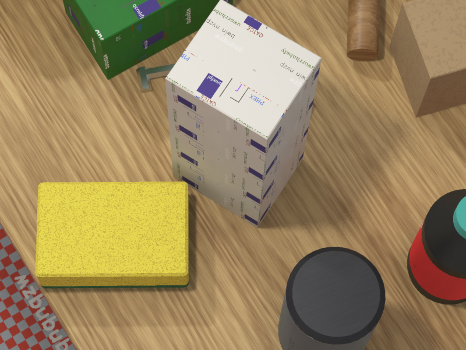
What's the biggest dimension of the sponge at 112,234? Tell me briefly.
The overall length of the sponge at 112,234 works out to 11 centimetres.
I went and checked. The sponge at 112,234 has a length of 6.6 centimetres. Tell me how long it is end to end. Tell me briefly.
The overall length of the sponge at 112,234 works out to 6.6 centimetres.
